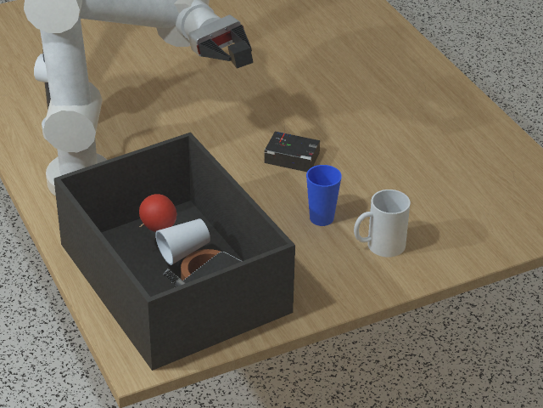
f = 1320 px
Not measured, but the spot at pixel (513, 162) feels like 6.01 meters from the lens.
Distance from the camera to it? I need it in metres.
2.88 meters.
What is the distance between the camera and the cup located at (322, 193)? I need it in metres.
2.64 meters.
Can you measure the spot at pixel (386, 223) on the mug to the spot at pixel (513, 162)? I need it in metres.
0.44 meters.
